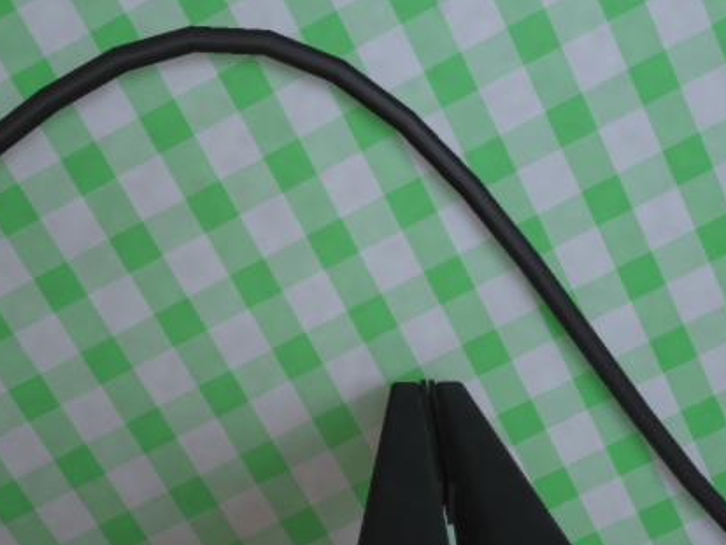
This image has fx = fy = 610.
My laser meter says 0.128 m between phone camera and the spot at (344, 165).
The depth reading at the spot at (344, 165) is 0.128 m.
